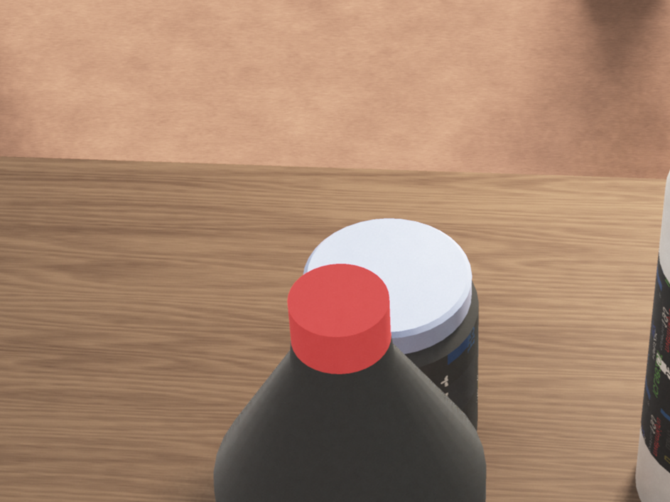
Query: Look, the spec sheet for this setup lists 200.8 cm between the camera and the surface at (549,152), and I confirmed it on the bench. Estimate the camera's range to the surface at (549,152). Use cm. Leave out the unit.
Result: 200.8
